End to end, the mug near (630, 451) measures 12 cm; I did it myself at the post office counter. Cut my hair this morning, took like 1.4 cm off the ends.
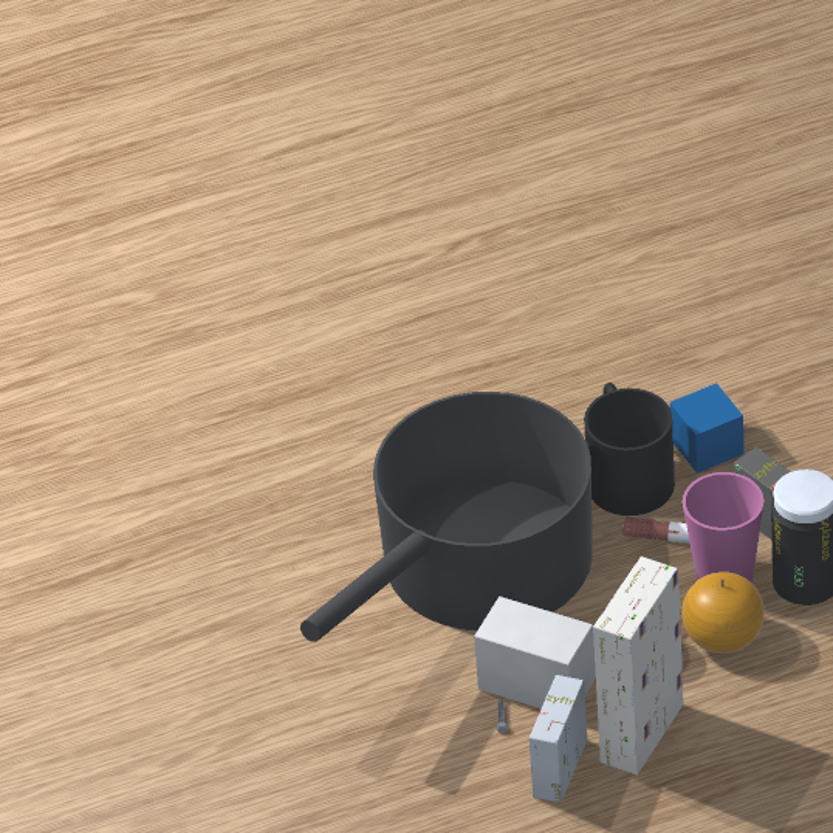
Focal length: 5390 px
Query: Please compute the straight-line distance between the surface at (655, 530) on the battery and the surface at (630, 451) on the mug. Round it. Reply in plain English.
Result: As the crow flies, the surface at (655, 530) on the battery to the surface at (630, 451) on the mug is 8 cm.
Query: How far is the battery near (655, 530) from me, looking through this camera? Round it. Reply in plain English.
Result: The depth of the battery near (655, 530) is 504 cm.
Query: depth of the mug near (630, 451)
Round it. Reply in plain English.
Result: The mug near (630, 451) is at a depth of 502 cm.
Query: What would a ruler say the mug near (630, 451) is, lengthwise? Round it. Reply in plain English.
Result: The overall length of the mug near (630, 451) works out to 12 cm.
